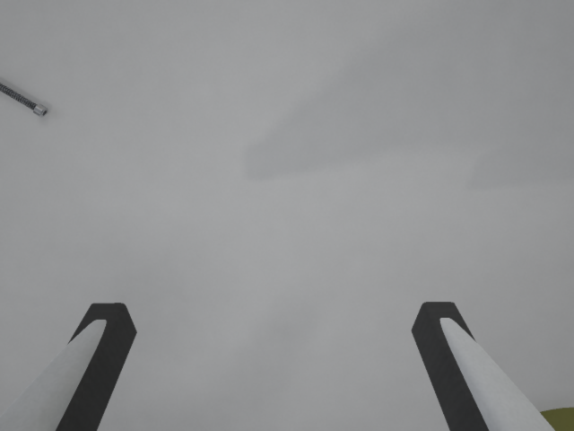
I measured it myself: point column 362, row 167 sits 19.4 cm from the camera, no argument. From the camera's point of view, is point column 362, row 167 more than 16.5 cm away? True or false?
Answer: True.
